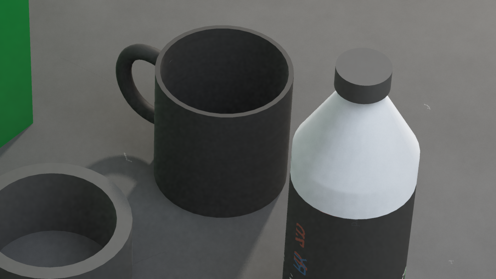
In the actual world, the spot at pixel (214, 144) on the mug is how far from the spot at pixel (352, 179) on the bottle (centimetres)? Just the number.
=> 15.5
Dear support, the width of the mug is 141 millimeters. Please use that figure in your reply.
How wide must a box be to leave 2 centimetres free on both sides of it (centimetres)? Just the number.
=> 18.1
